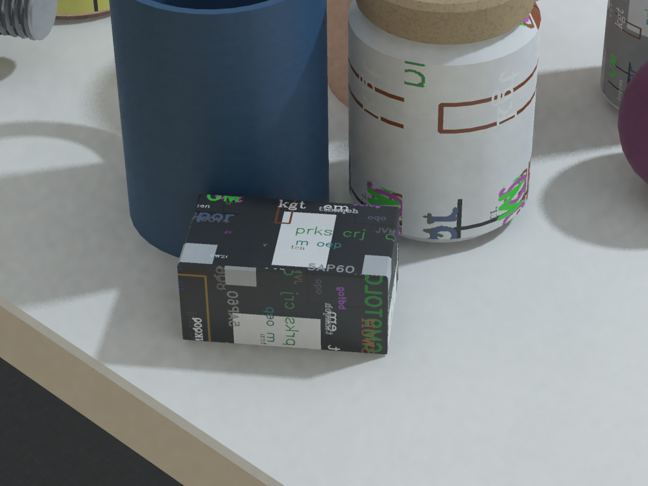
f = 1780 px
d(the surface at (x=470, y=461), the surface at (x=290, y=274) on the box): 8.2 cm.
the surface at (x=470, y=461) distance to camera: 53.7 cm.
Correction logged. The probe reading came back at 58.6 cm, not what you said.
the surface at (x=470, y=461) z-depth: 58.6 cm.
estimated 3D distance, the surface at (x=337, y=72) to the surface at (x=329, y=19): 2.3 cm.
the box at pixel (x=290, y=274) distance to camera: 61.1 cm.
